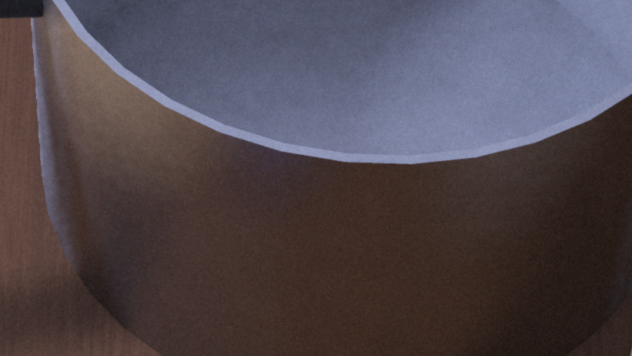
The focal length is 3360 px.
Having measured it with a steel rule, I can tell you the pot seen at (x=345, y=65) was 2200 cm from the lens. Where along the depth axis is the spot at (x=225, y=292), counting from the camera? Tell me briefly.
The spot at (x=225, y=292) sits about 95 cm away.
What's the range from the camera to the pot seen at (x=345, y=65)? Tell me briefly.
About 106.4 cm, going by the photo. Is 2200 cm a typo?
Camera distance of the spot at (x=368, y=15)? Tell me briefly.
Somewhere near 107.9 cm.
